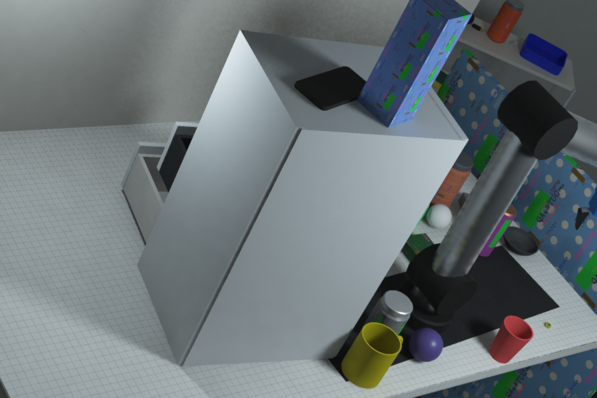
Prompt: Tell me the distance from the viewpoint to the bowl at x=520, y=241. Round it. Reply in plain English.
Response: 2.8 metres from the camera.

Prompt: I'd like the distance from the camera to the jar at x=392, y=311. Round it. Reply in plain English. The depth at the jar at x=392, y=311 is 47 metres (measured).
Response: About 2.3 metres, going by the photo. Is 47 metres a typo?

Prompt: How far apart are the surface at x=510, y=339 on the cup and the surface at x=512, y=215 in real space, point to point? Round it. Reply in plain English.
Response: I'd say 0.3 metres.

